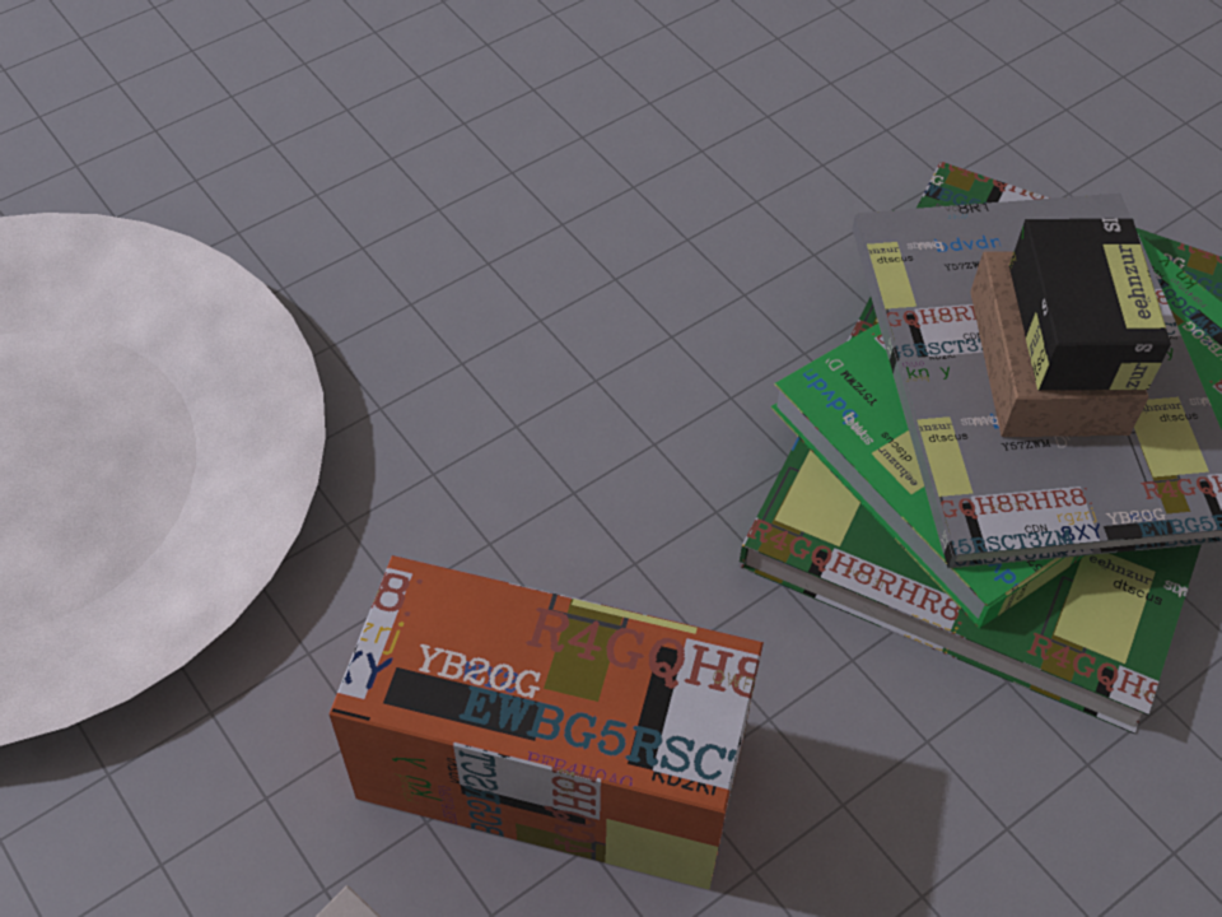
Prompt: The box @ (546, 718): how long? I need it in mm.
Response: 130 mm

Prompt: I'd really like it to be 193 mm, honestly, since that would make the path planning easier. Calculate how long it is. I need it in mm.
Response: 130 mm

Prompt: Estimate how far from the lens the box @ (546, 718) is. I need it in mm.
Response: 486 mm

